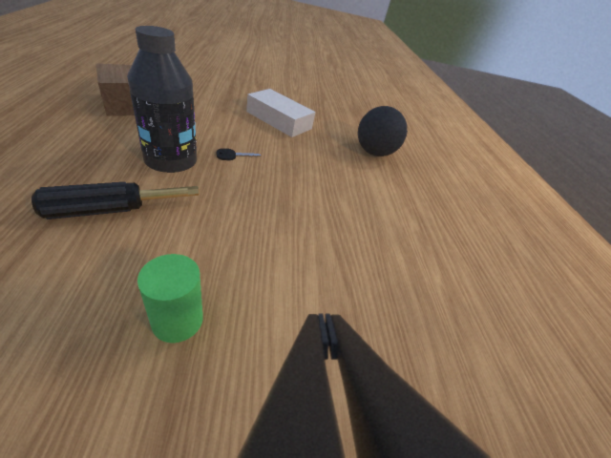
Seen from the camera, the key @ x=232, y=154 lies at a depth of 37.2 cm.
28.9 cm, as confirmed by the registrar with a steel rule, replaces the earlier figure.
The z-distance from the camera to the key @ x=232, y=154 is 28.9 cm.
